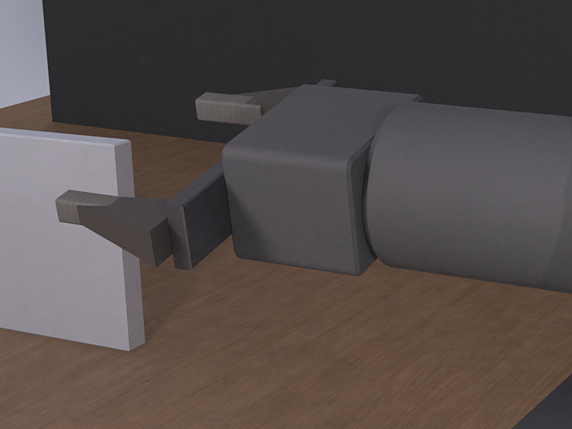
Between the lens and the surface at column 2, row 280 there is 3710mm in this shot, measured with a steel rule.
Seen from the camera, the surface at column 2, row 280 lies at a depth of 3710mm.
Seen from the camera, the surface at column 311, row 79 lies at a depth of 5420mm.
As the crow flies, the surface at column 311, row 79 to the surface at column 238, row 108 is 4867mm.
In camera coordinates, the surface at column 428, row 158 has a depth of 471mm.
